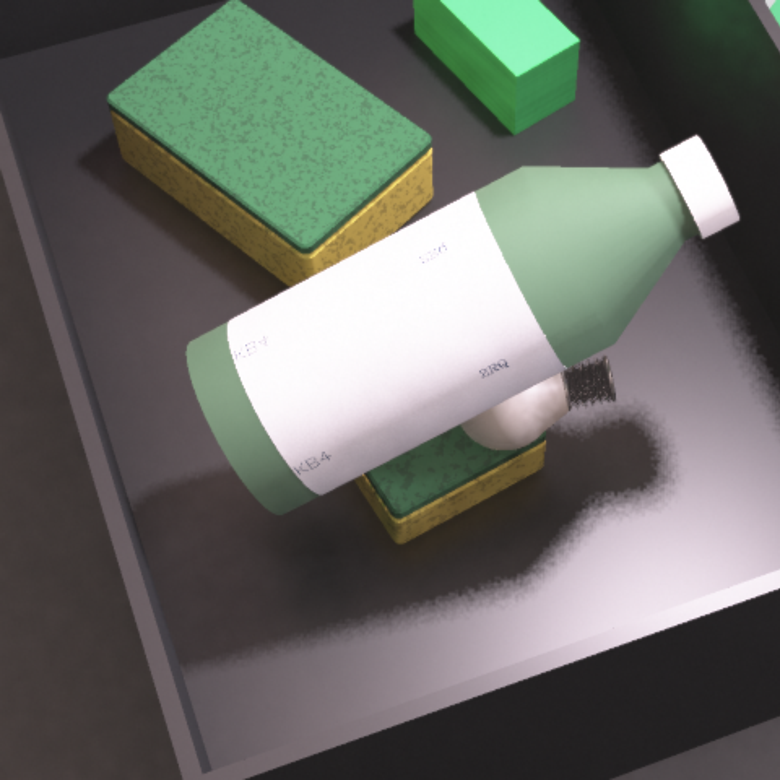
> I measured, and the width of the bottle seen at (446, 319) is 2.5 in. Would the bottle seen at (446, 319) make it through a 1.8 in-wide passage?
No.
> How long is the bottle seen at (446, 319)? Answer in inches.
The longest visible dimension of the bottle seen at (446, 319) is 7 in.
